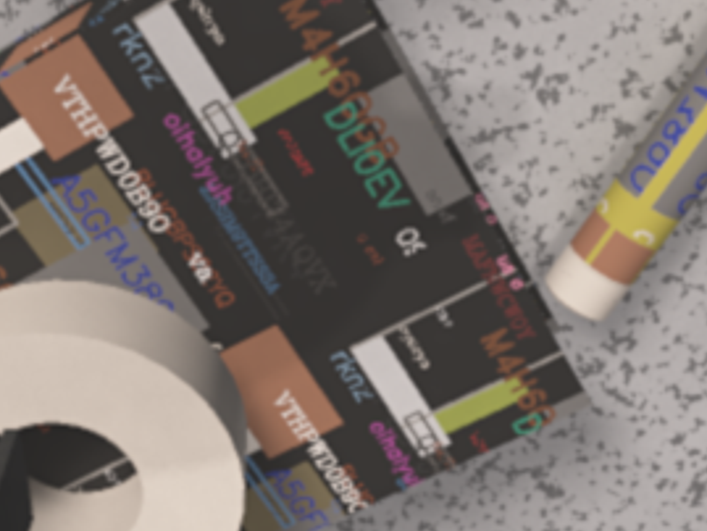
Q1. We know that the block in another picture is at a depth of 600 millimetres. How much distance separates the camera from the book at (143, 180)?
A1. about 202 millimetres

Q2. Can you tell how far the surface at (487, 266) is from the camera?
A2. about 214 millimetres

